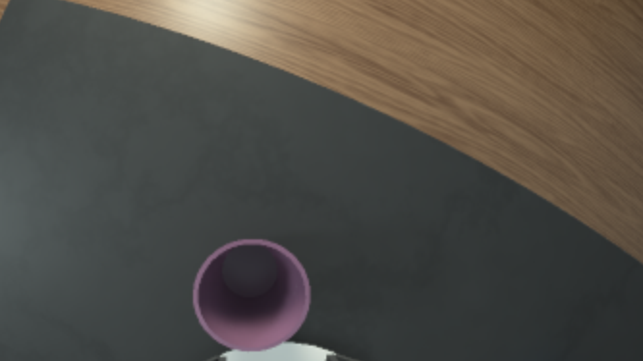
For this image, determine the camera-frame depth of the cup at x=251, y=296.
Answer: 33.8 cm
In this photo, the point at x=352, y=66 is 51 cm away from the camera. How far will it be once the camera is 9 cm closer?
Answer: 42 cm
